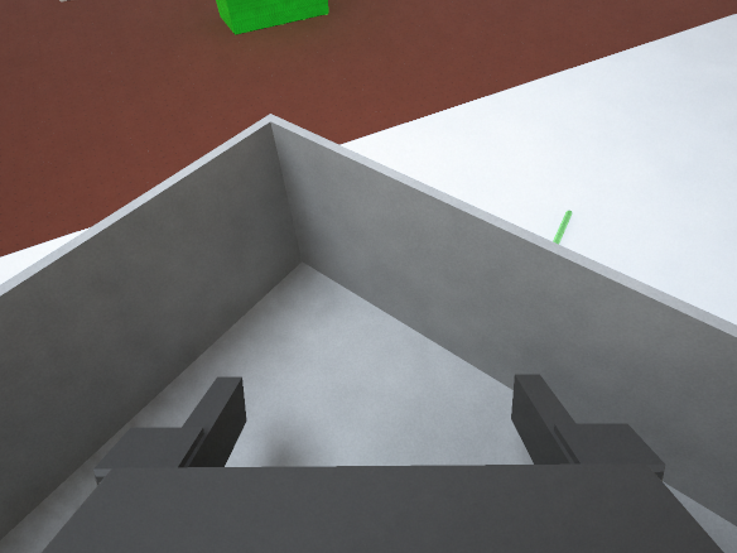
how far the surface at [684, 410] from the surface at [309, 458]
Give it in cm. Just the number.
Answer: 11.8
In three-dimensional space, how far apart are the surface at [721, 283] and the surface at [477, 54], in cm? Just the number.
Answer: 191.1
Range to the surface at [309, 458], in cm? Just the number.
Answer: 15.4
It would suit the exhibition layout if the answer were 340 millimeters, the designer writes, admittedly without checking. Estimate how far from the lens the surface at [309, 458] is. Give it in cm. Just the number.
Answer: 15.4
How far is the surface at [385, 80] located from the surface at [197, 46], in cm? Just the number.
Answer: 89.6
